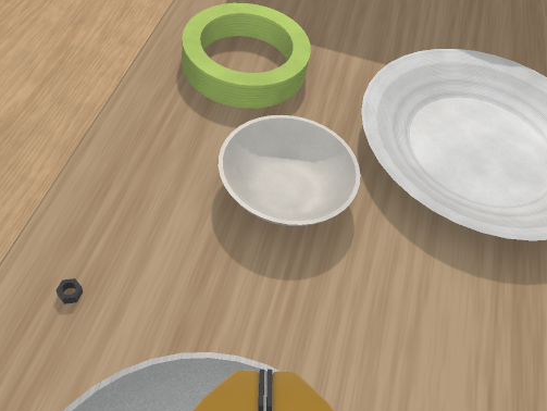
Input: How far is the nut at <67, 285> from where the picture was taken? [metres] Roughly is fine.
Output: ~0.37 m
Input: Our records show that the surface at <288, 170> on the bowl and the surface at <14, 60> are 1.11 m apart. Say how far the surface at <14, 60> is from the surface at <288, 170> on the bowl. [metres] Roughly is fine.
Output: 1.11 m
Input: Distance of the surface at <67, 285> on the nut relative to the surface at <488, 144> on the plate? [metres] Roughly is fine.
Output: ~0.33 m
